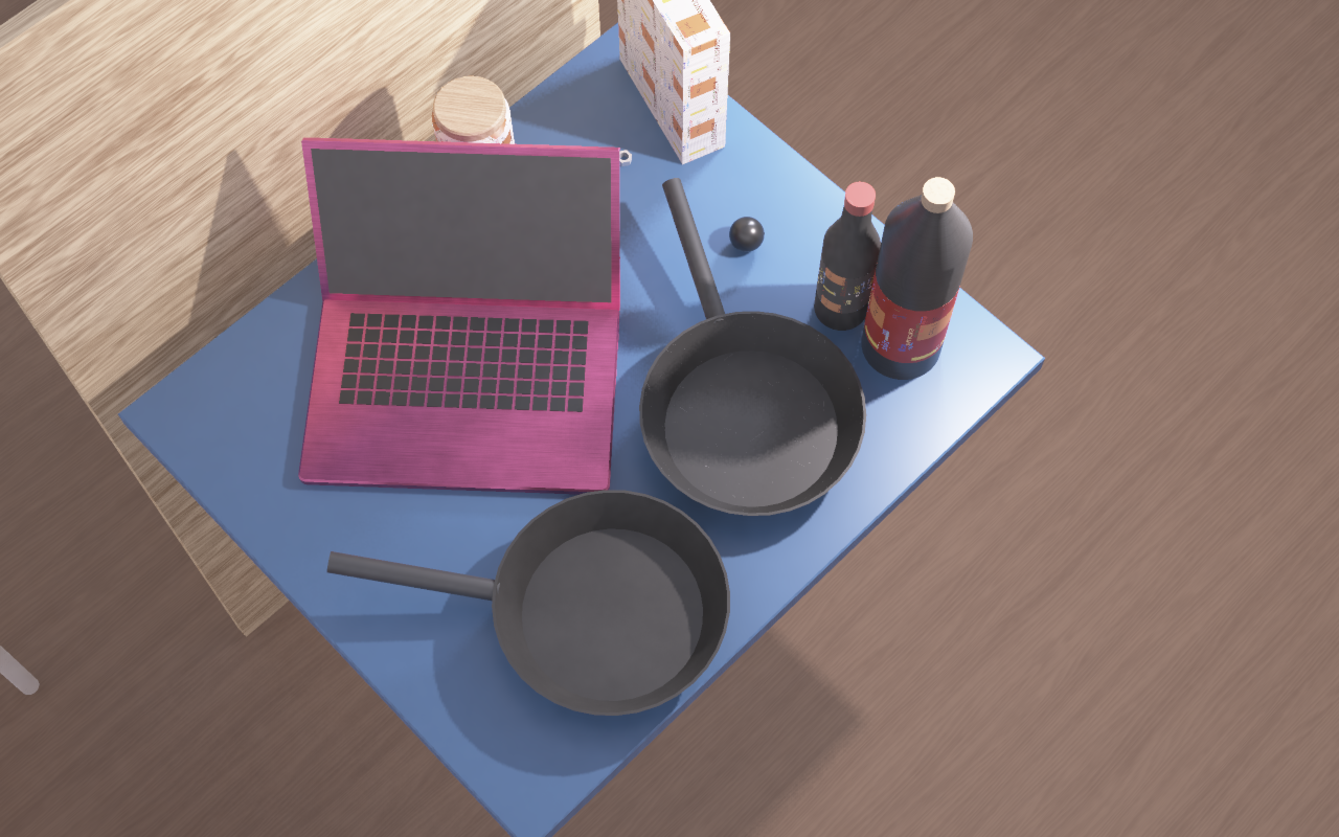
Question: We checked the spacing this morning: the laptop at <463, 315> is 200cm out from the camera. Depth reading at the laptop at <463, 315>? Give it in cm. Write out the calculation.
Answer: Distance = 200.0 cm (from the question)
So the depth is 200.0 cm.
